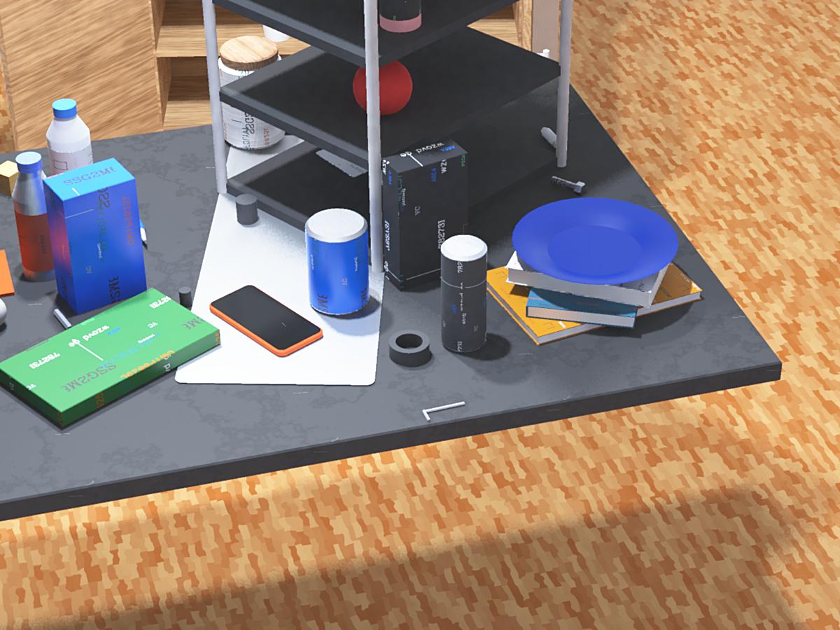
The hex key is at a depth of 2.2 m.
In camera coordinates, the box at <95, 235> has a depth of 2.3 m.
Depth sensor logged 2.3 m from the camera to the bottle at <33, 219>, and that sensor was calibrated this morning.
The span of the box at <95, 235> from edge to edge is 0.1 m.
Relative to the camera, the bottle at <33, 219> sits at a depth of 2.3 m.
